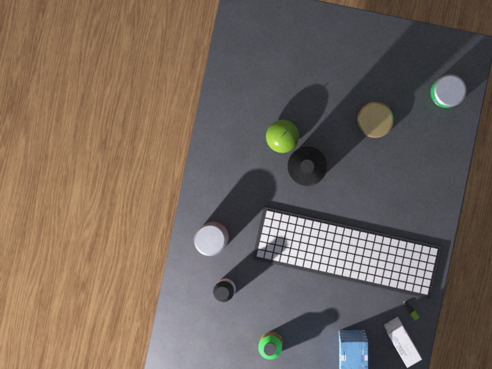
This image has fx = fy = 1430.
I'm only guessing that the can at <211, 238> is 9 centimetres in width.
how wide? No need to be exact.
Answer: 8 centimetres.
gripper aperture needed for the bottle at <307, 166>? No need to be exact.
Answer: 9 centimetres.
